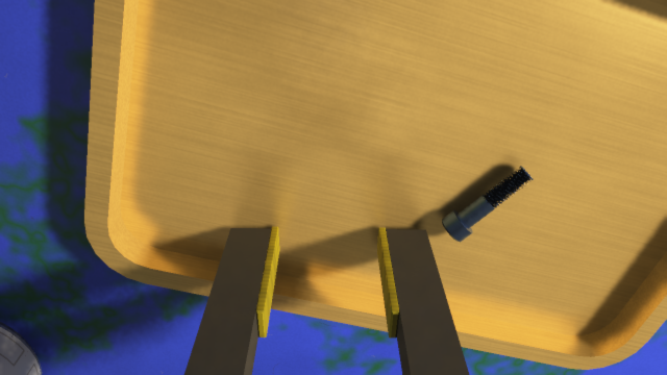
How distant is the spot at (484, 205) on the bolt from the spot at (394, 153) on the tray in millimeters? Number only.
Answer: 32
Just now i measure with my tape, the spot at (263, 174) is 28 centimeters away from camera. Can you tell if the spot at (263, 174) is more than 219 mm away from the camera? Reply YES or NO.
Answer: YES
